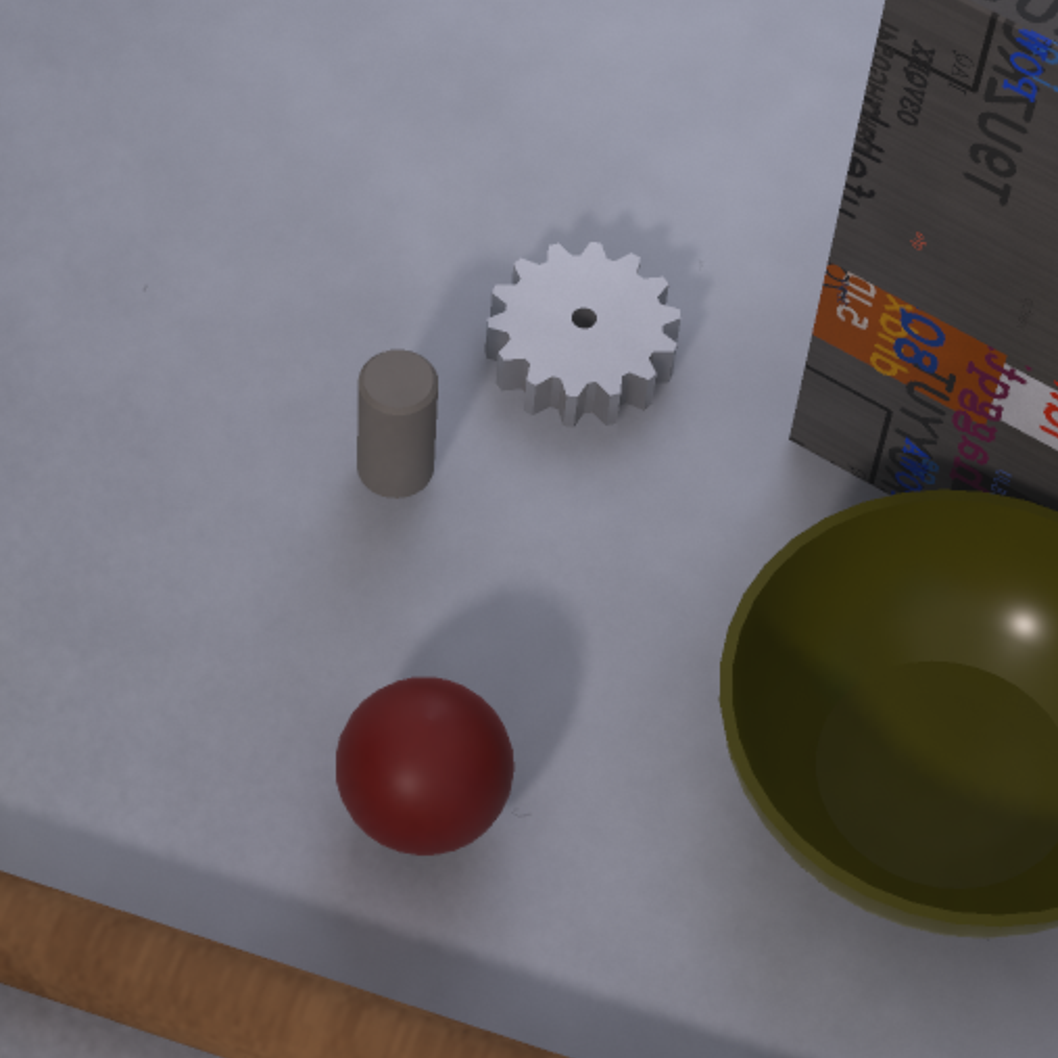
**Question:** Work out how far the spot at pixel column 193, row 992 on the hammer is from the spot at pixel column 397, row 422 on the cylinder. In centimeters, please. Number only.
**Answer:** 15.8

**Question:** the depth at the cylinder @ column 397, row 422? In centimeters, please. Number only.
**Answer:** 80.1

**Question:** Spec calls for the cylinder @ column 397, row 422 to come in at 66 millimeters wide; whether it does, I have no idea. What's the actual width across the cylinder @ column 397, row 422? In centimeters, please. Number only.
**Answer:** 1.9

